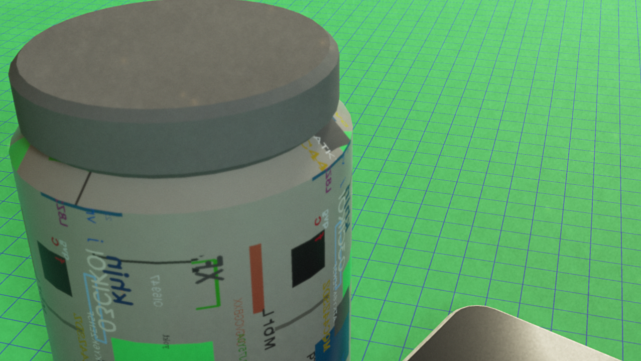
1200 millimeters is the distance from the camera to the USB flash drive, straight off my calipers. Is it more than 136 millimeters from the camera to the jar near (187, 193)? Yes.
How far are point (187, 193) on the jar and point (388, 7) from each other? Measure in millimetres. ~376 millimeters.
